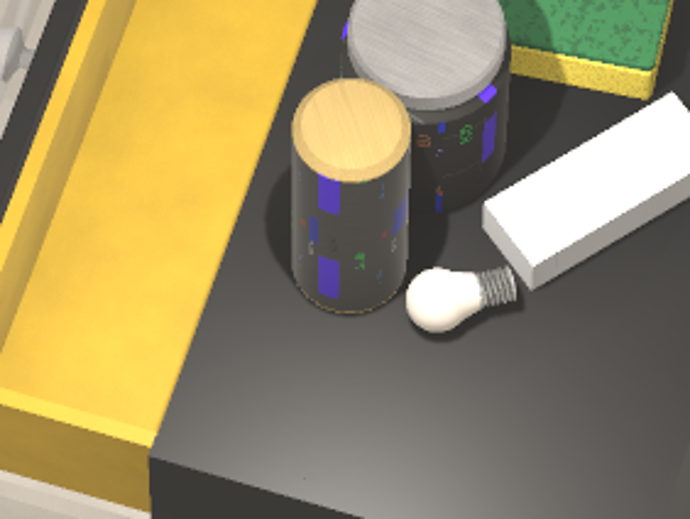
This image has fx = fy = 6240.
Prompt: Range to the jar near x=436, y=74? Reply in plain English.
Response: The jar near x=436, y=74 sits 2.8 meters from the camera.

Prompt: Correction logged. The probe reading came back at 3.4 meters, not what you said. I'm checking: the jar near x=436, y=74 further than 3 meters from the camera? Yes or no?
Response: yes

